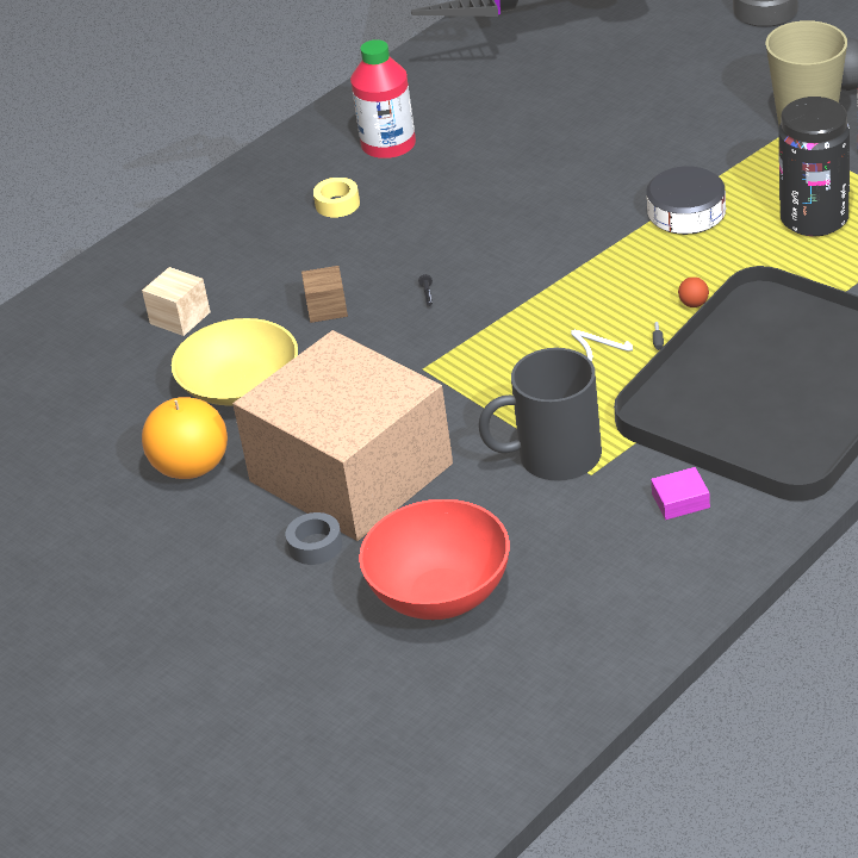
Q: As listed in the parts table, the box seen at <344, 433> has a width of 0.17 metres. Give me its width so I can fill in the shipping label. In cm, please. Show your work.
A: True size ≈ 17.0 cm (given)
Answer: 17.0 cm
